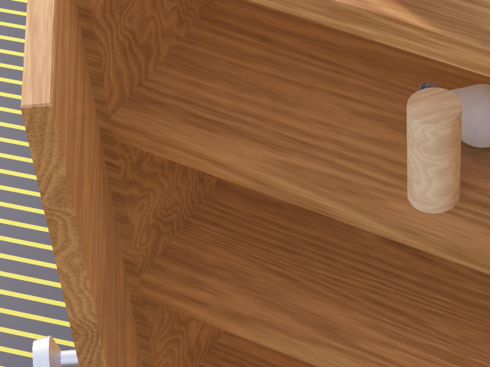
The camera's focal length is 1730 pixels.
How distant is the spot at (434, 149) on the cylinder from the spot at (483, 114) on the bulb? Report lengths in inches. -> ~2.2 inches
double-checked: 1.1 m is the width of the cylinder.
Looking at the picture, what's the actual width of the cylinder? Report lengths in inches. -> I think there's been a mix-up: it looks like 1.1 inches, not 1.1 m.
